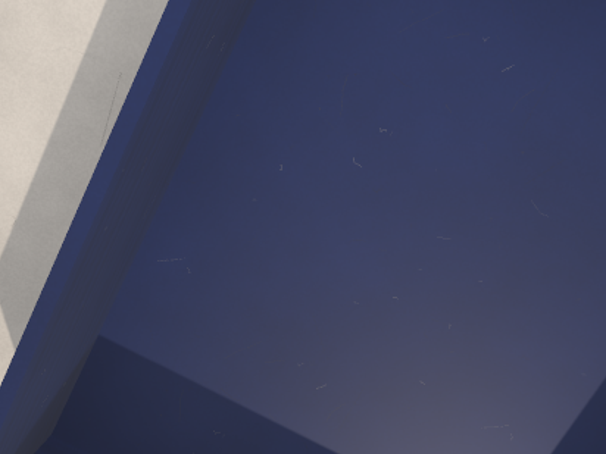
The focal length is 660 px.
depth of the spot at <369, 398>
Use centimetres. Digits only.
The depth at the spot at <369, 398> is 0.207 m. 20.7
